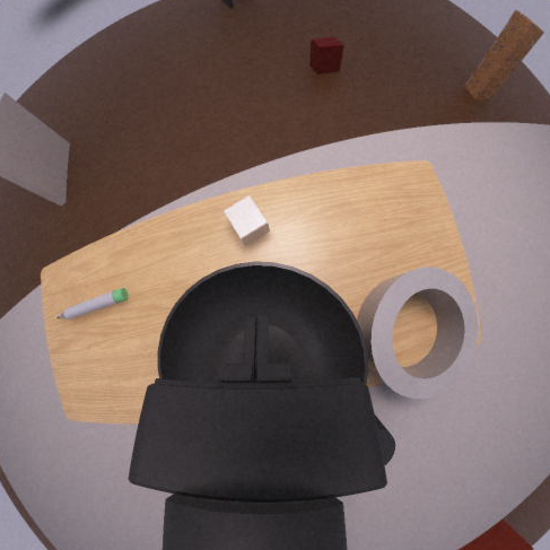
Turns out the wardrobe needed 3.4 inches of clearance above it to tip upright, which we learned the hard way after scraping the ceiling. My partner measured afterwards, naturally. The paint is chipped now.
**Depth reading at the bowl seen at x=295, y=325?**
roughly 8.7 inches

